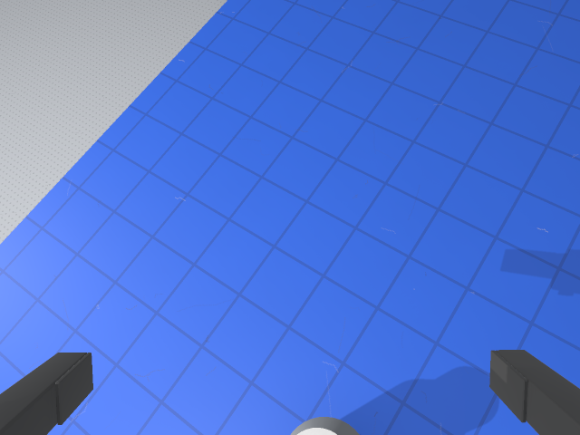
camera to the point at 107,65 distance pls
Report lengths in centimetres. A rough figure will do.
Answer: ~148 centimetres
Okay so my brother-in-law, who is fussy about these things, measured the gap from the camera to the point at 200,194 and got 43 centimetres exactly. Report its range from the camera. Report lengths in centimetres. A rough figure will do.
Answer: 43 centimetres
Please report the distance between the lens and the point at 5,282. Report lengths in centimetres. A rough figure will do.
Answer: ~42 centimetres
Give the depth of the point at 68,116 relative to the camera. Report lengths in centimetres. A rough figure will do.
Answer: ~141 centimetres
